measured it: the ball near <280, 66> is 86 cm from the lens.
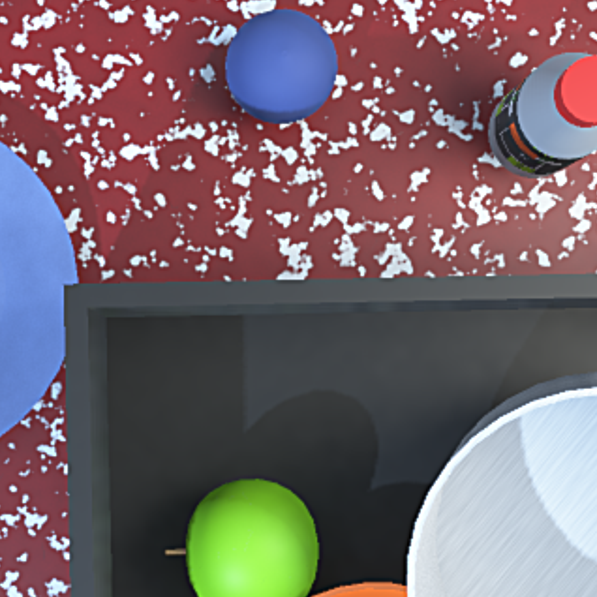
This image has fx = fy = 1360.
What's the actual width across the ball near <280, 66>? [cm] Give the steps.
Depth: about 86.0 cm (given)
Edge pixels: (226, 66), (336, 66)
Apparent span = 336 - 226 = 110 px
True span = depth * apparent span / focal length = 86.0 * 110 / 1360 = 7.0 cm
